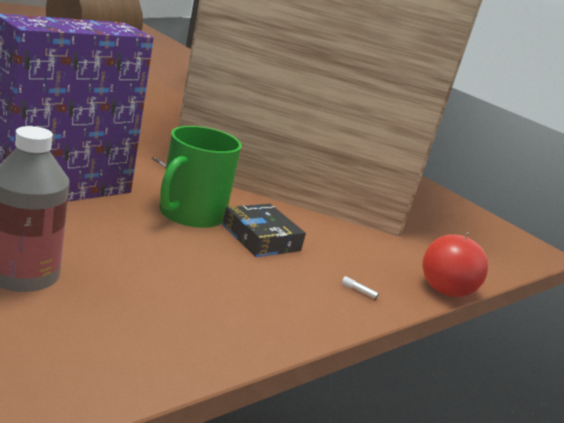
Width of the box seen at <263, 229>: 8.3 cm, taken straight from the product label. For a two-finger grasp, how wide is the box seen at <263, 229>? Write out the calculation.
Actual size ~ 8.3 cm (as stated)
So the width is 8.3 cm.
